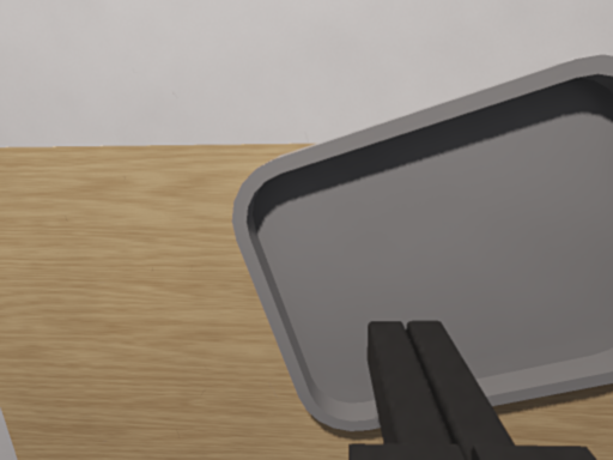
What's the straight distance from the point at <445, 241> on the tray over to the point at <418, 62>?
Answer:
8.5 centimeters
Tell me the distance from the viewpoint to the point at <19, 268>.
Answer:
20.7 centimeters
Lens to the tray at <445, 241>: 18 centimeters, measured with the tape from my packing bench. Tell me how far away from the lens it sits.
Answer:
18 centimeters
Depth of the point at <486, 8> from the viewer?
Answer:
15.3 centimeters
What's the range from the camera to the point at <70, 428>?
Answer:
24.1 centimeters
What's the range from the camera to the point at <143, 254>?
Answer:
19.9 centimeters
